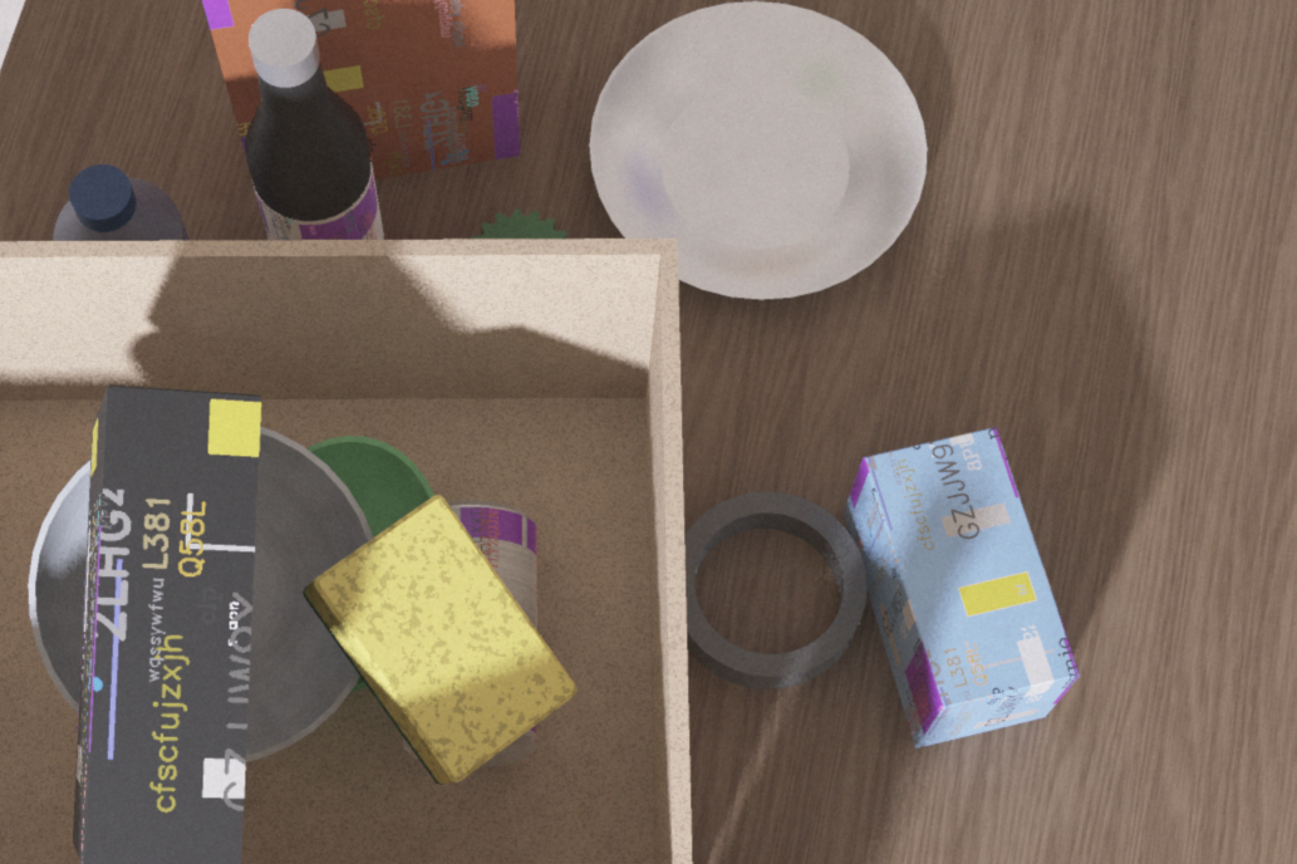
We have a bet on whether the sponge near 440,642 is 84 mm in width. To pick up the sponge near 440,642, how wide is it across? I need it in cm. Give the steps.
Depth ≈ 96.2 cm
Opposite edges: (370, 691), (510, 593)
Size in pixels = √((510 − 370)² + (691 − 593)²) = 171 px
Focal length ≈ 2110 px
Real size = depth × size in pixels / focal length = 96.2 × 171 / 2110 = 7.8 cm
